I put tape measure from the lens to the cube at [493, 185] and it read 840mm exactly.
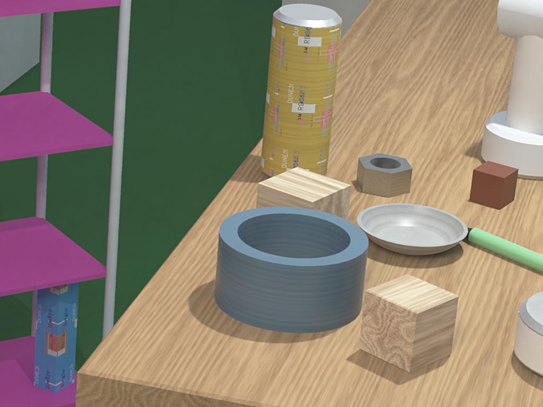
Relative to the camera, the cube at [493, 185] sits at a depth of 840mm.
